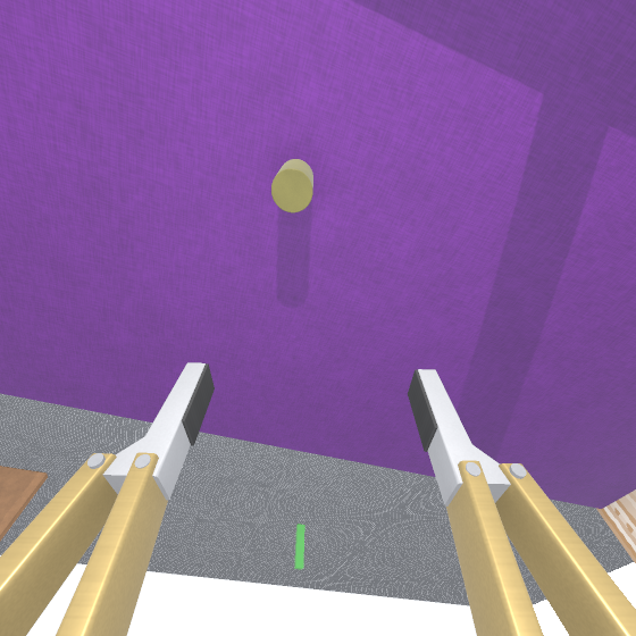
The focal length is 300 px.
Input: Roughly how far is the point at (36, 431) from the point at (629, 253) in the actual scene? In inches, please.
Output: Straight line: 113 inches.
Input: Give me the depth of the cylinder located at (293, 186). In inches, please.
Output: About 11.5 inches.
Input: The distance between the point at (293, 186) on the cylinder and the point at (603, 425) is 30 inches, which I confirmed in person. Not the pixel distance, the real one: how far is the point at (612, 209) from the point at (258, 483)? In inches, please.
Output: 100.8 inches
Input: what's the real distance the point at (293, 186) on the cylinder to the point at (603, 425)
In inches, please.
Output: It comes to 30 inches.
